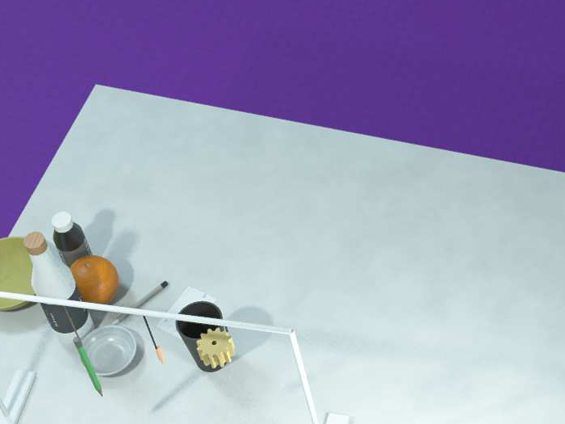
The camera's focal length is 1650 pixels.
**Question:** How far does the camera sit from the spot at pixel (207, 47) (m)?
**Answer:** 3.93 m.

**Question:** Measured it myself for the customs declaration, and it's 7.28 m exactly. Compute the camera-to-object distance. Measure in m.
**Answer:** 7.28 m.

